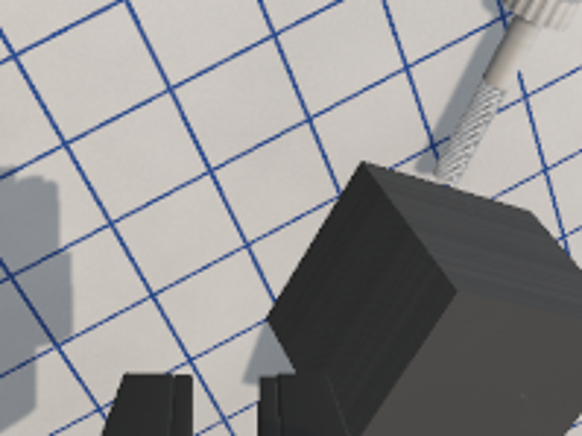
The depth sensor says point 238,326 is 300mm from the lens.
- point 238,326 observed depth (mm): 300
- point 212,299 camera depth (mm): 293
